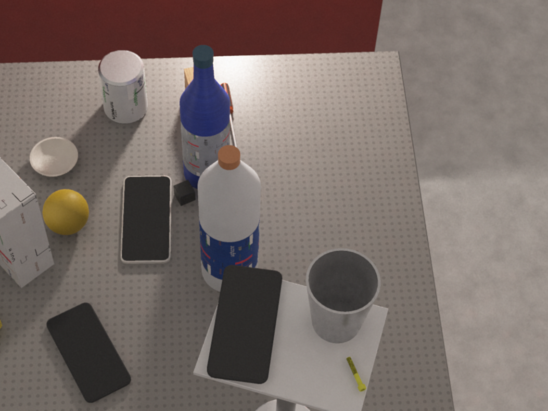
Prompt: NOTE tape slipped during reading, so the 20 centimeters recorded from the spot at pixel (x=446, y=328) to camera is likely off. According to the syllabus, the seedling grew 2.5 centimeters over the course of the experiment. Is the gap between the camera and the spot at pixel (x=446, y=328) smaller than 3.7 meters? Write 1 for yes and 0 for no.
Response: 1

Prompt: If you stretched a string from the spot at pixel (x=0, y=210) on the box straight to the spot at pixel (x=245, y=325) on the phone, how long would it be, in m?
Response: Approximately 0.43 meters

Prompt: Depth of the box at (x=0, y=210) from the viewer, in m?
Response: Approximately 1.62 meters

